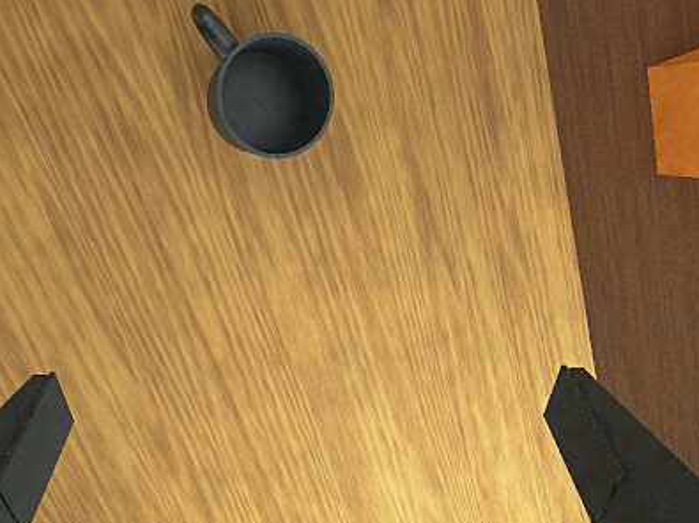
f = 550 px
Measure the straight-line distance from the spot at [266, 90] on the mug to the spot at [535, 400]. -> Around 41.8 cm.
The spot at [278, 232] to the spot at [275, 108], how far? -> About 10 cm apart.
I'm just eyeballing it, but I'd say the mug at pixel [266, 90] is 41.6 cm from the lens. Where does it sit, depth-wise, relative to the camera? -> Depth: 42.9 cm.
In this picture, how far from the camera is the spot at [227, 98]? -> Estimated at 42.1 cm.
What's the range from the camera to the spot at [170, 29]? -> The depth is 40.1 cm.
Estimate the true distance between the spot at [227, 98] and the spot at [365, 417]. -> About 31.8 cm.
